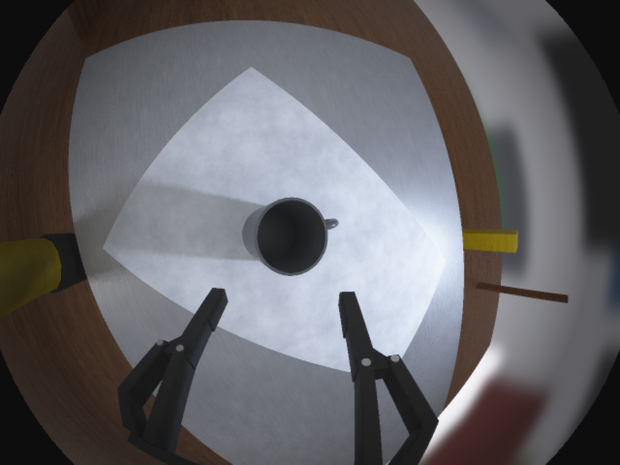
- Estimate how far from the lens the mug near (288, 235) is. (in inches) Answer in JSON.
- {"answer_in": 11.8}
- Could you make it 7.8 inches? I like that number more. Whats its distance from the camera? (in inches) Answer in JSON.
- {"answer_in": 11.8}
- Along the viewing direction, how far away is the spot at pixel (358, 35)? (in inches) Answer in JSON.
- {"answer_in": 48.6}
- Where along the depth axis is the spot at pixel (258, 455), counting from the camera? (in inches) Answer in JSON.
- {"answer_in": 10.7}
